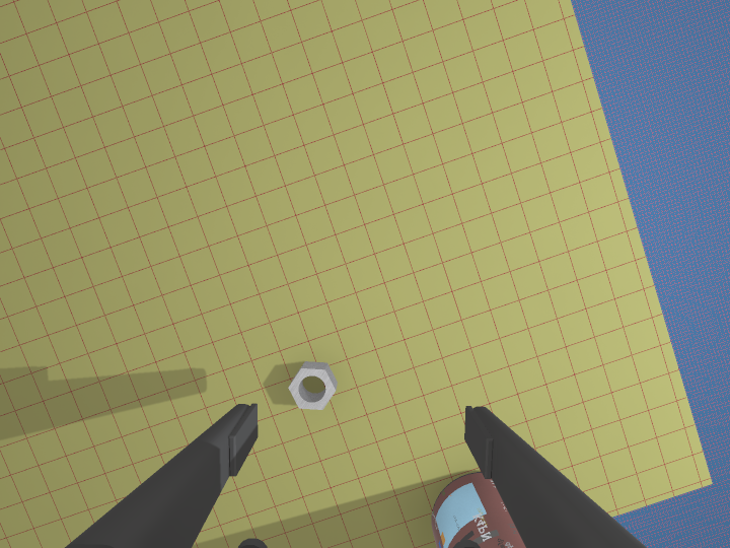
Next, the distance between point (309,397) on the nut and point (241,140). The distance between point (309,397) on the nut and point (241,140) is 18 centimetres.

That's given as 18 centimetres.

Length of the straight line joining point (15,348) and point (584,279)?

I get 40 centimetres.

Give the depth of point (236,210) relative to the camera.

It's 23 centimetres away.

